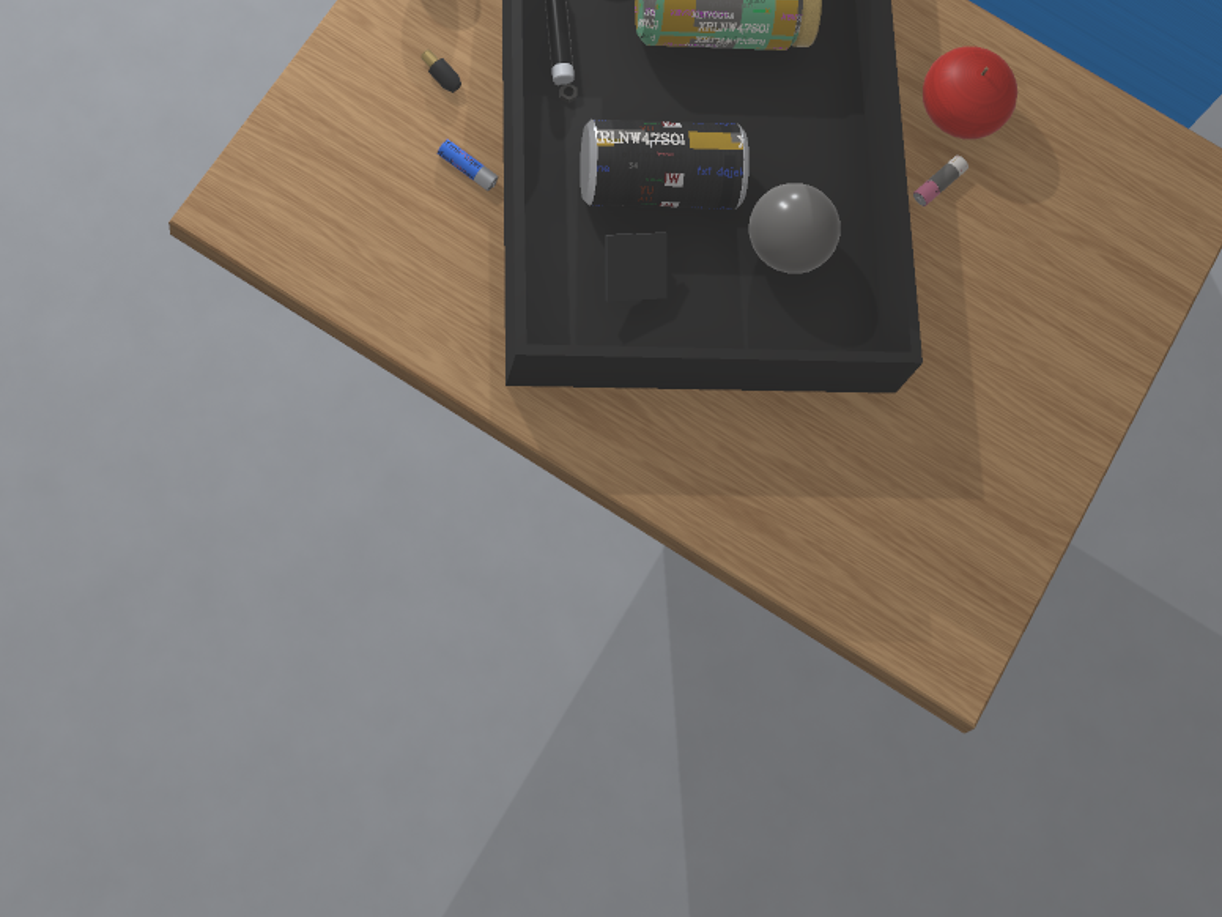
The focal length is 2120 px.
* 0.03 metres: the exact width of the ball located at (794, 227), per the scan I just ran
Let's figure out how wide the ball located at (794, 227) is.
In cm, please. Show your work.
Actual span ≈ 3.0 cm (from the question)
There's nothing to calculate: the width is 3.0 cm.
